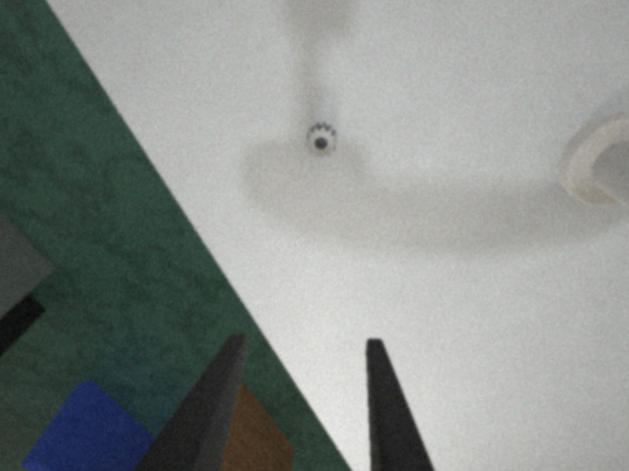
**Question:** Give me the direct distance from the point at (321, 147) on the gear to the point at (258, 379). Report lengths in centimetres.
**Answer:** Looks like 176.2 cm.

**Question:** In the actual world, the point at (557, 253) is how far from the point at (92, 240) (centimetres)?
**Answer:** Looks like 157 cm.

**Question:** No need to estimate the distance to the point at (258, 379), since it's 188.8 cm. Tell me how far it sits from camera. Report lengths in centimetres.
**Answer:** Based on your figure, 188.8 cm.

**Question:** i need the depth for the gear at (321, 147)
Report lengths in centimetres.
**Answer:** The depth is 34.5 cm.

